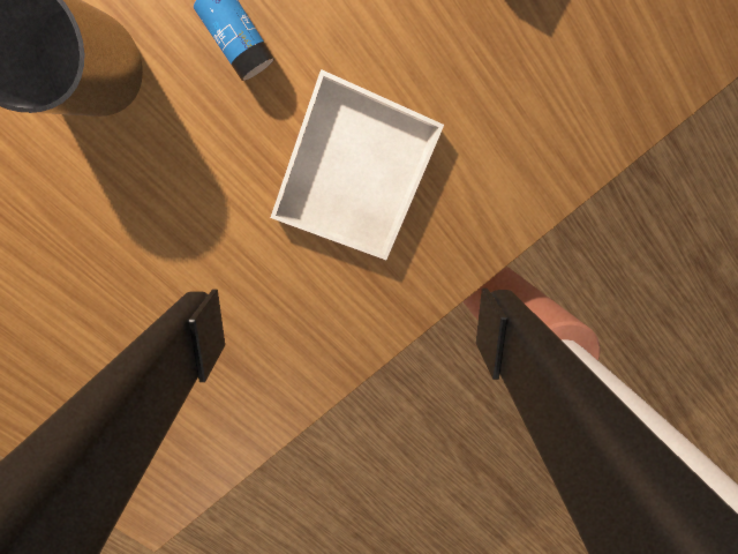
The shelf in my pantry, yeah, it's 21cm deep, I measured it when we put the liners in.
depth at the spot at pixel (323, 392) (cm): 48.9
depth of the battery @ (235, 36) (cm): 34.1
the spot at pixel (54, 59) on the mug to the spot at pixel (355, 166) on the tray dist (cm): 26
